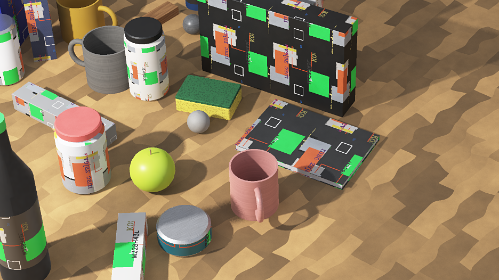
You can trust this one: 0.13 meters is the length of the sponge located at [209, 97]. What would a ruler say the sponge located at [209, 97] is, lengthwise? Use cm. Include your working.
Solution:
True size = 13.0 cm (from the question)
There's nothing to calculate: the length is 13.0 cm.
